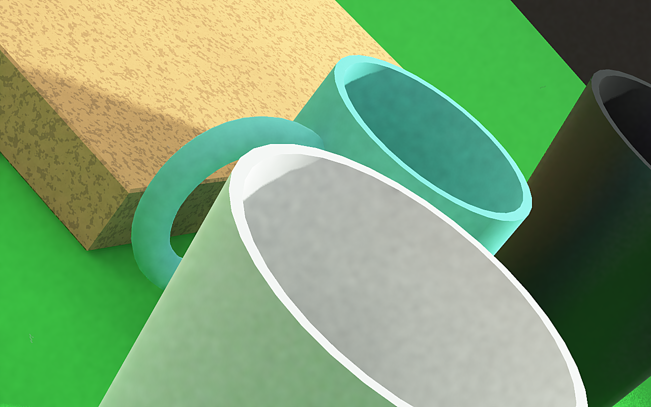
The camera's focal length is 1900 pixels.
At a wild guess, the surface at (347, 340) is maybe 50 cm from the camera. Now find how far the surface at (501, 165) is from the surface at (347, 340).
~12.8 cm
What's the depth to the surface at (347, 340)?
~41.3 cm
